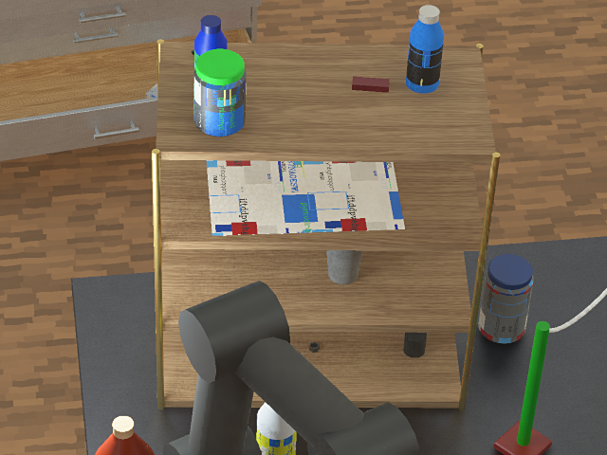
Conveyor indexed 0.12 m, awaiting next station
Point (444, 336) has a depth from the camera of 3.34 m.
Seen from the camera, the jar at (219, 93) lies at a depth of 2.81 m.
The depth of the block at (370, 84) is 2.96 m.
